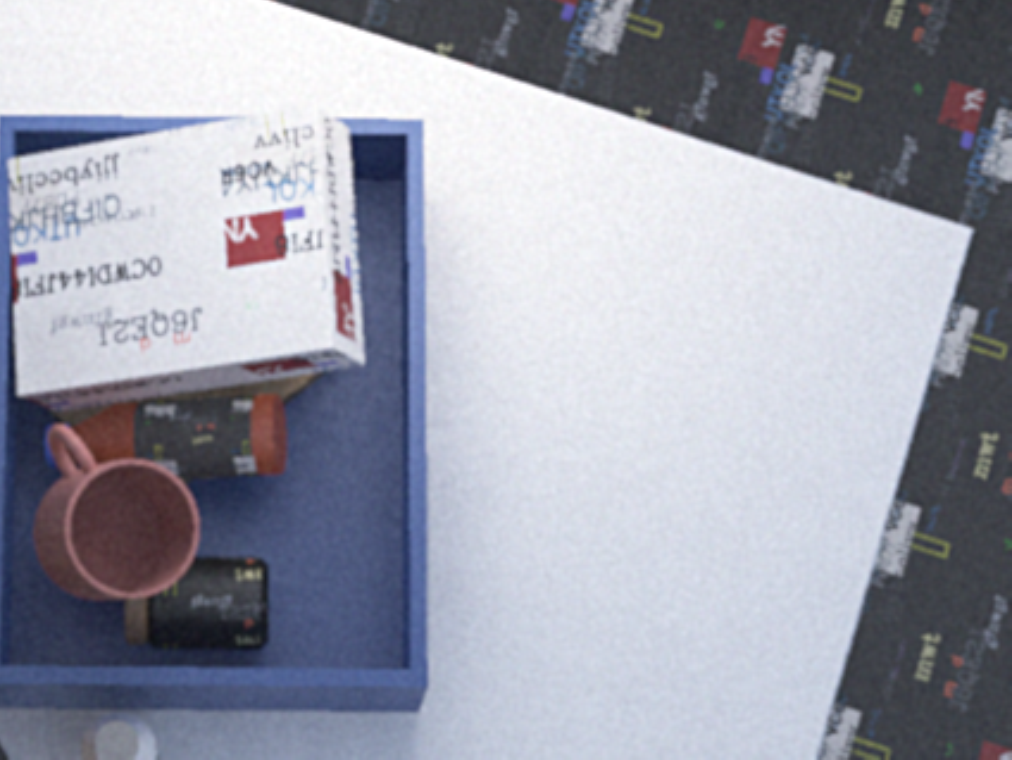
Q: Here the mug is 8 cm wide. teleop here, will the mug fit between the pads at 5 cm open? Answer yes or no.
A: No
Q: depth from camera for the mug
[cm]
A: Approx. 186 cm
